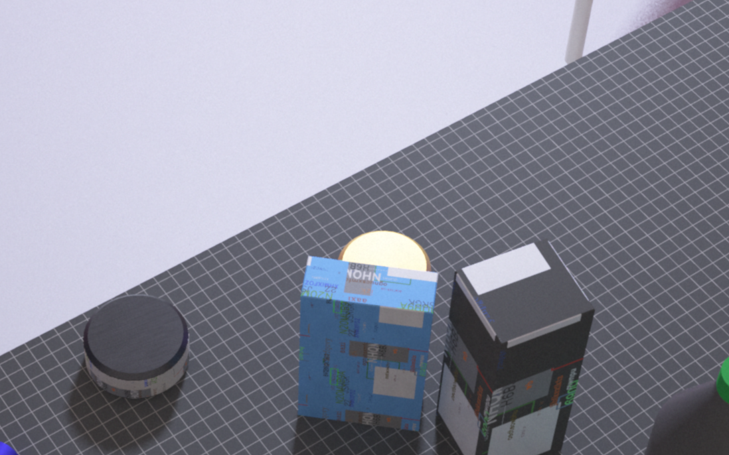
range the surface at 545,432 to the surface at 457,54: 5.2 feet
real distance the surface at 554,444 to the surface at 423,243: 0.8 feet
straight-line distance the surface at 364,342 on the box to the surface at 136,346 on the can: 0.7 feet
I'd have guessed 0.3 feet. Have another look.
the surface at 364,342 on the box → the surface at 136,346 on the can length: 0.7 feet
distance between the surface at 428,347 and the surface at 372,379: 0.2 feet
